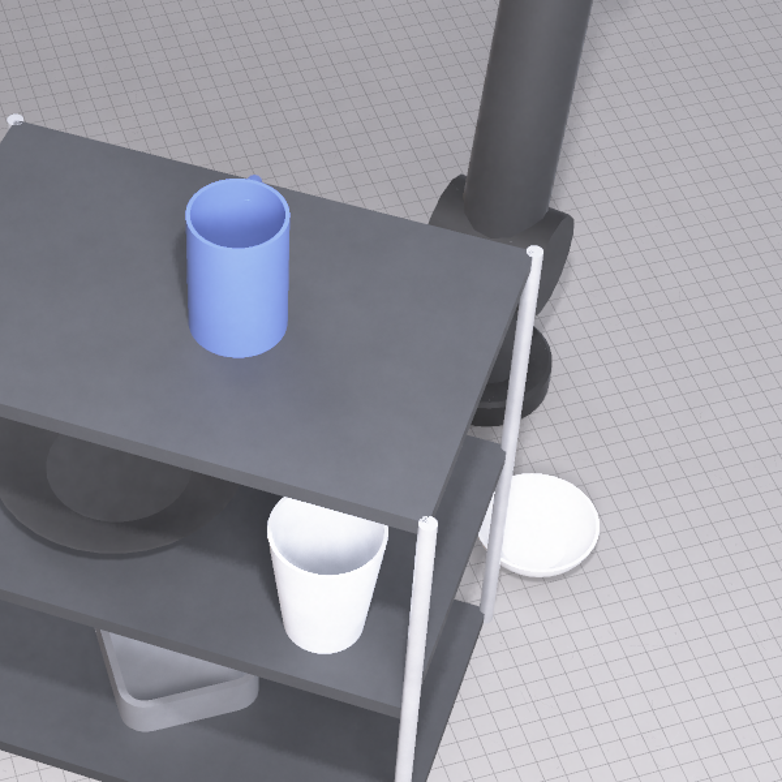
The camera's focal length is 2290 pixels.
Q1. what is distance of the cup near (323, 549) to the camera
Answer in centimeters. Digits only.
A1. 174

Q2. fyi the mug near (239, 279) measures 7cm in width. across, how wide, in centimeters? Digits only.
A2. 7

